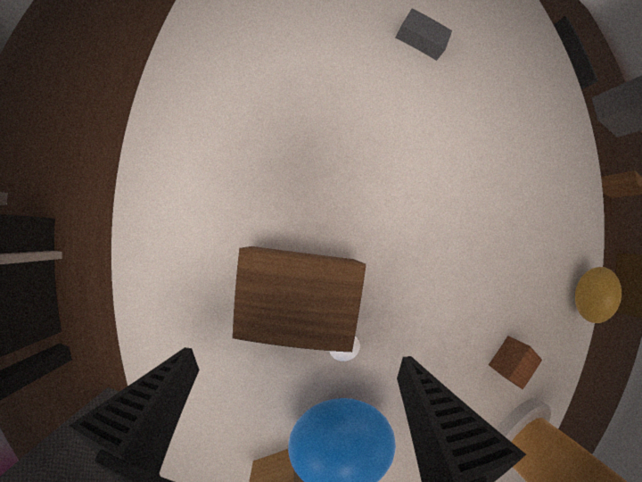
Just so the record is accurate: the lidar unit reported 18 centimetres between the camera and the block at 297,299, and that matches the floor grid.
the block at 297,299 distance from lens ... 18 centimetres
